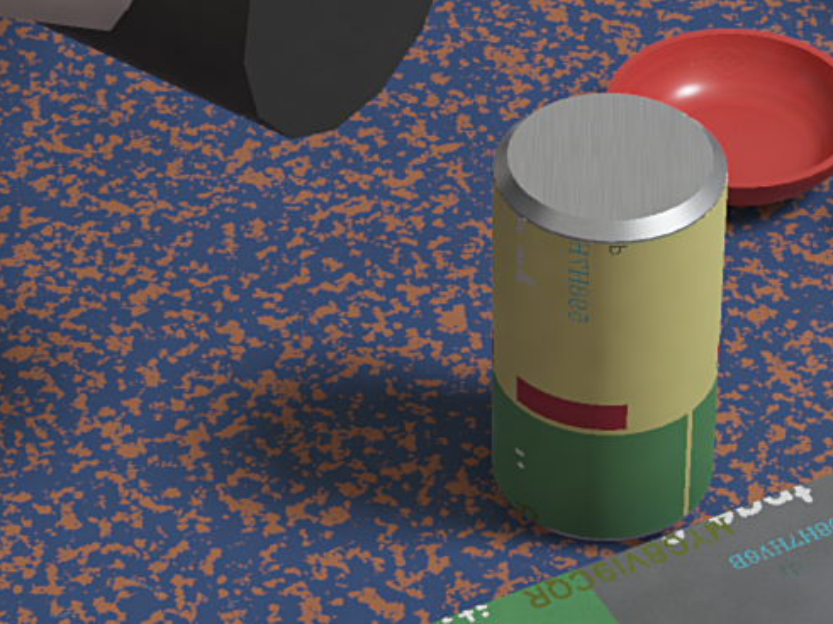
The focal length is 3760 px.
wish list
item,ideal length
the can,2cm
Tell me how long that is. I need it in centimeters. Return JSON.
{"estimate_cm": 13.3}
